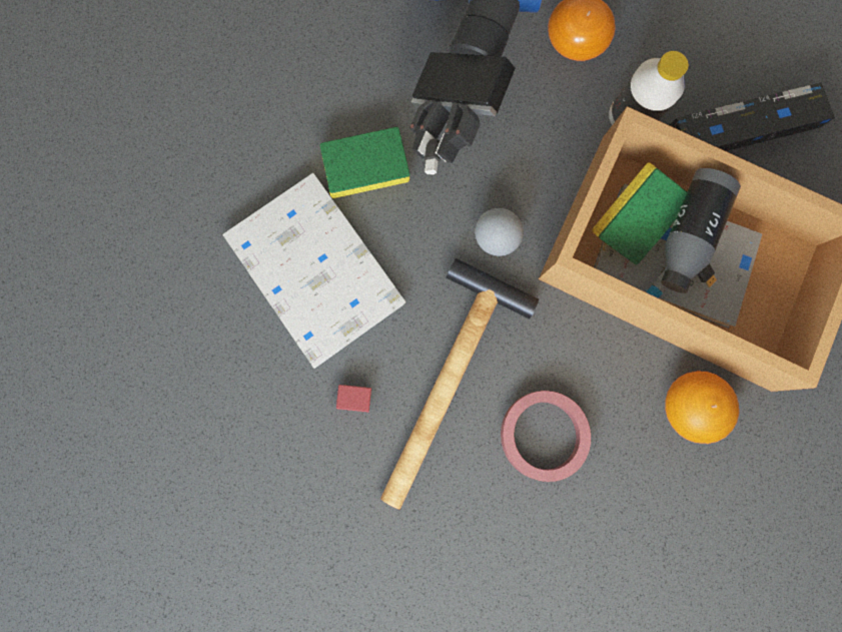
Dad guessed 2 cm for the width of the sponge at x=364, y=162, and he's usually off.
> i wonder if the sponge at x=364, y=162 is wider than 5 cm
Yes.
